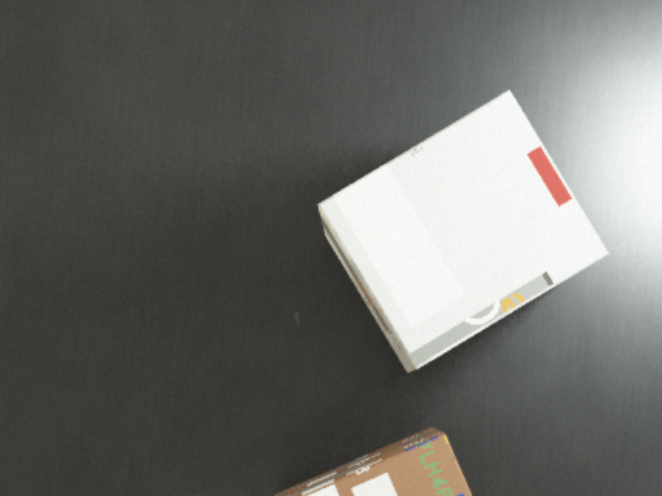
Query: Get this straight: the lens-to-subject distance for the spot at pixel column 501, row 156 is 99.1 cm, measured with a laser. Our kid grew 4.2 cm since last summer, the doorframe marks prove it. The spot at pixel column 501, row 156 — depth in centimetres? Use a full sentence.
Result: Seen from the camera, the spot at pixel column 501, row 156 lies at a depth of 99.1 cm.
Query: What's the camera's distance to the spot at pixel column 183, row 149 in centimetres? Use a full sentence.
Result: The distance from the camera to the spot at pixel column 183, row 149 is 119.5 cm.
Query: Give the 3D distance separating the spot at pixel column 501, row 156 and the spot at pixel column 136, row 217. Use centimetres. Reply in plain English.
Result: Straight-line distance, the spot at pixel column 501, row 156 to the spot at pixel column 136, row 217: 24.5 cm.
